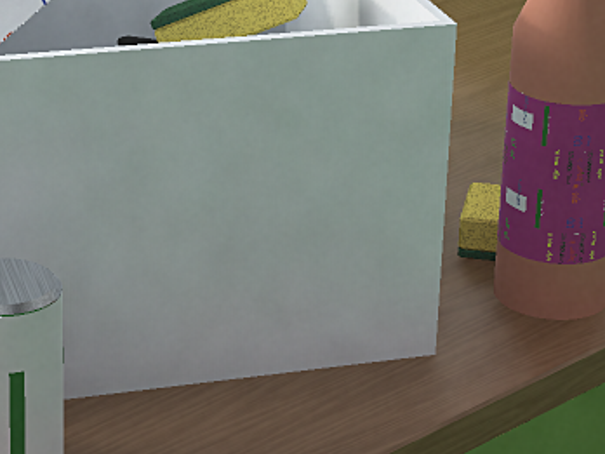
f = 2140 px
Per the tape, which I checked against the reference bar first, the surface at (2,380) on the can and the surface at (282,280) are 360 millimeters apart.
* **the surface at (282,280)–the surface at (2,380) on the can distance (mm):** 360
